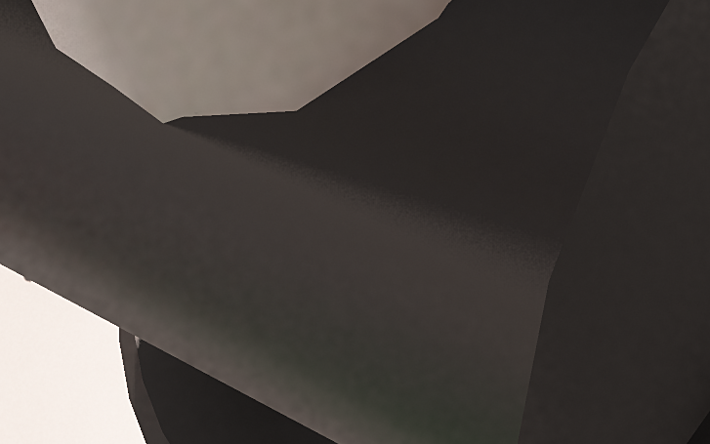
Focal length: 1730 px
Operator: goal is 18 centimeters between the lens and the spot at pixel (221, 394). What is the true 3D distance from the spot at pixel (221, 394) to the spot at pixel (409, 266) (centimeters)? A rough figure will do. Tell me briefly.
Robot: roughly 11 centimeters
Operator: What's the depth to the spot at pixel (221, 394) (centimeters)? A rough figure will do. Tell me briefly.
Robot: Estimated at 26 centimeters.
